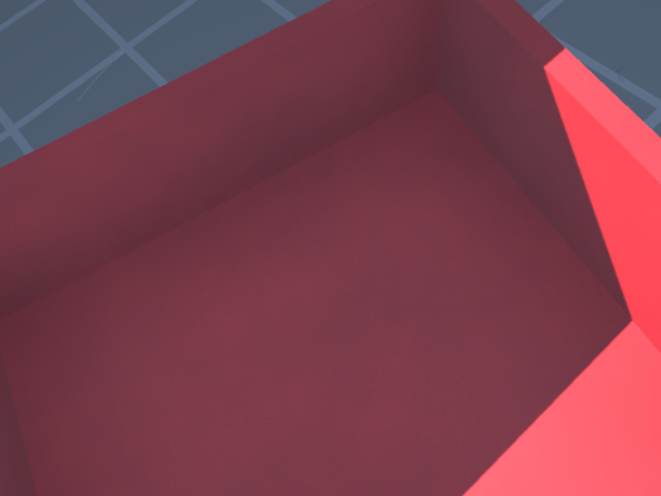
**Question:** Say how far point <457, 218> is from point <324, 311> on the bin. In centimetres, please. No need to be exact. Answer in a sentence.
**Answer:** In the real scene, point <324, 311> on the bin and point <457, 218> are separated by 5 cm, point to point.

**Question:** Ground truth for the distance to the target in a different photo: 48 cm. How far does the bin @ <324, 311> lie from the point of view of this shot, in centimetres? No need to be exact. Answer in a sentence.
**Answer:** The distance from the camera to the bin @ <324, 311> is 17 cm.

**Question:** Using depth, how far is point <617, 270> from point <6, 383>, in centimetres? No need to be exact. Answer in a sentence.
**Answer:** Taking depth into account, point <617, 270> and point <6, 383> are 17 cm apart.

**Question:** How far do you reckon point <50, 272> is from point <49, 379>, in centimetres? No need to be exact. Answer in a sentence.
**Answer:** A straight line from point <50, 272> to point <49, 379> would be 3 cm long.

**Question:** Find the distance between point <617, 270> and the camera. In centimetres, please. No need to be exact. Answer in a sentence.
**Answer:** The camera sees point <617, 270> at a depth of 16 cm.

